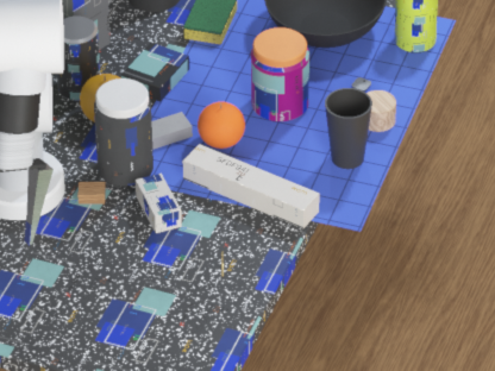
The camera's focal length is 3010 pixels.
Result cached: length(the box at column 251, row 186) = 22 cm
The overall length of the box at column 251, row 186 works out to 22 cm.
